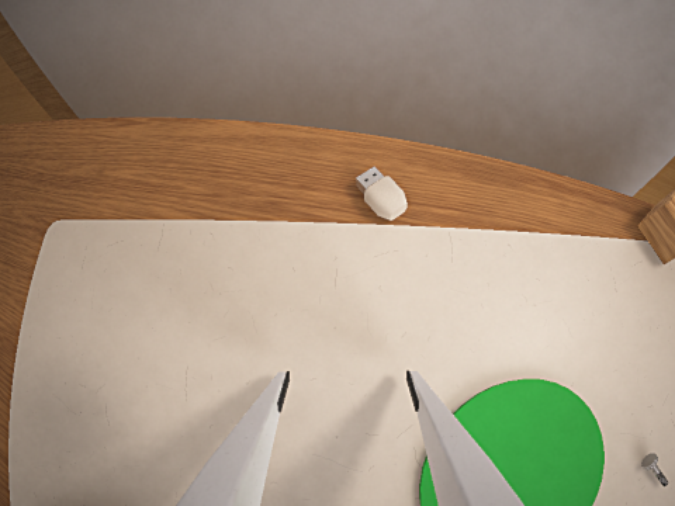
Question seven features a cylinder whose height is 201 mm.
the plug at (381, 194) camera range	164 mm
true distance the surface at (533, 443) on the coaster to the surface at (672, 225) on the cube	142 mm
